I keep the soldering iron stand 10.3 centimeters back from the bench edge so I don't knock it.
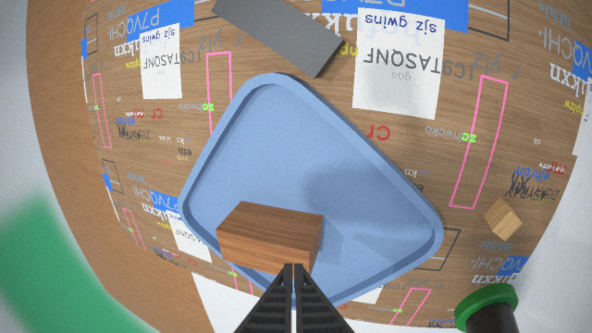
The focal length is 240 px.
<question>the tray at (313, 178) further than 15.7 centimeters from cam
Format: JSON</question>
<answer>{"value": true}</answer>
